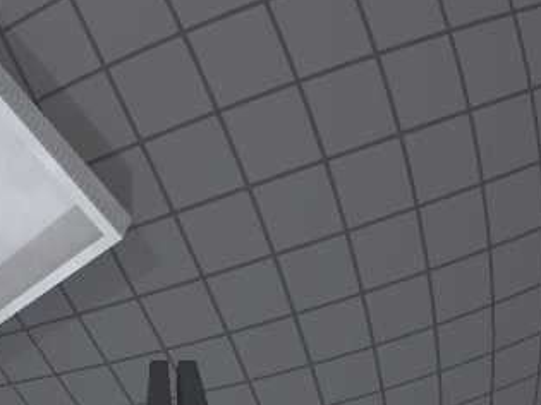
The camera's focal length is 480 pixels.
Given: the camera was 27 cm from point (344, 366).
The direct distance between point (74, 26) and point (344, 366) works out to 23.3 cm.
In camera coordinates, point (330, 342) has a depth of 26.2 cm.
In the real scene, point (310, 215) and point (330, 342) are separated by 8 cm, point to point.
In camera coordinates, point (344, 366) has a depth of 27 cm.
